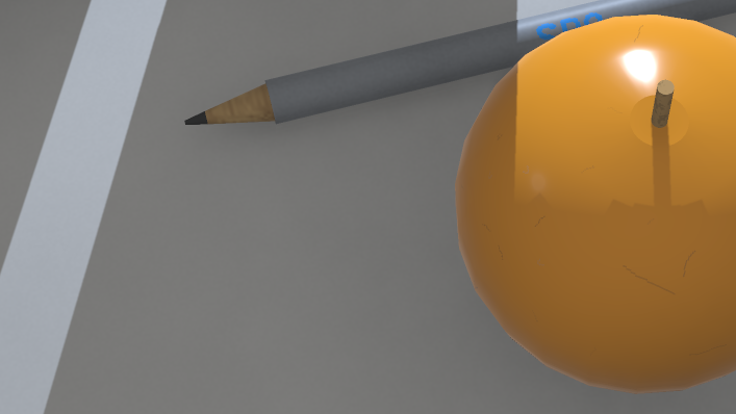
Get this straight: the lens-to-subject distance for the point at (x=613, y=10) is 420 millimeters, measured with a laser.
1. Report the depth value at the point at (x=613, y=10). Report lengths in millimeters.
420 millimeters
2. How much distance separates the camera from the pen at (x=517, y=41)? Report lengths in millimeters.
418 millimeters
